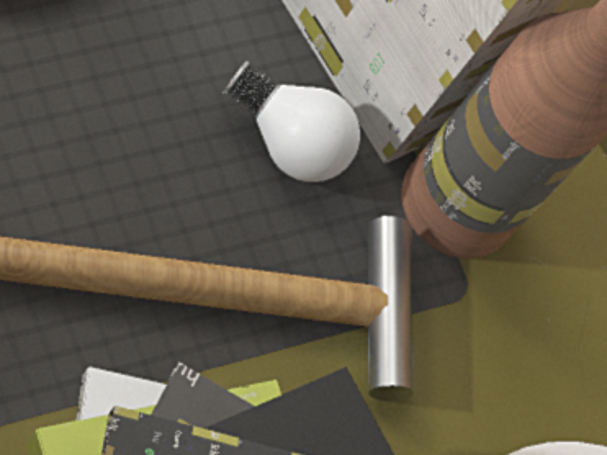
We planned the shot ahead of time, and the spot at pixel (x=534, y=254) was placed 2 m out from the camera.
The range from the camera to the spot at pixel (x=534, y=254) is 2 m.
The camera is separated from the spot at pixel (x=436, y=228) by 2 m.
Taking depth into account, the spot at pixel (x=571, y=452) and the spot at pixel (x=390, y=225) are 0.2 m apart.
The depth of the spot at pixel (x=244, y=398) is 1.8 m.
